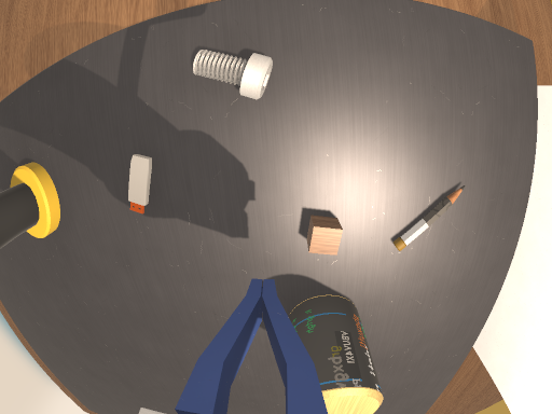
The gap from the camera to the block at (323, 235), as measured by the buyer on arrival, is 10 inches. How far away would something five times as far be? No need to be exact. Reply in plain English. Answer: It works out to 50 inches.
